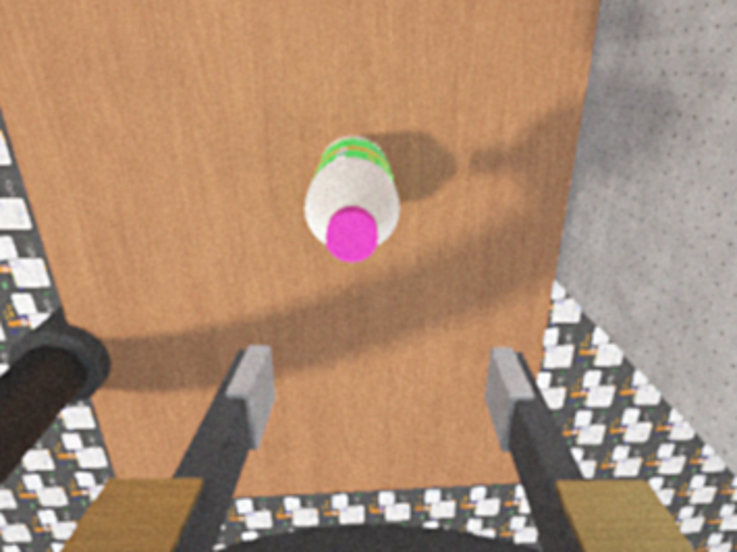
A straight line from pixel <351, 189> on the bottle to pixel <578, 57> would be 10 inches long.
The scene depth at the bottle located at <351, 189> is 10.1 inches.
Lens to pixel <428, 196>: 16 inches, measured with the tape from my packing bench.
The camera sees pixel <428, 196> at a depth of 16 inches.
